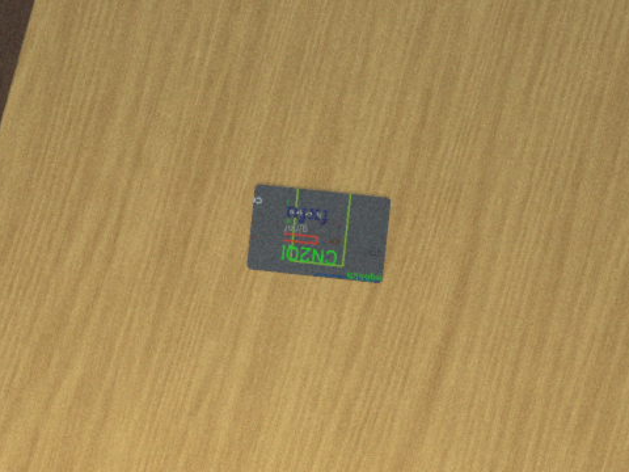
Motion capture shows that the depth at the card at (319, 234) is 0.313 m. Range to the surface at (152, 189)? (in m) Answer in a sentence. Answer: The distance between the lens and the surface at (152, 189) is 0.318 m.
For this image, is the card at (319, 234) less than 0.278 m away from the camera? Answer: no
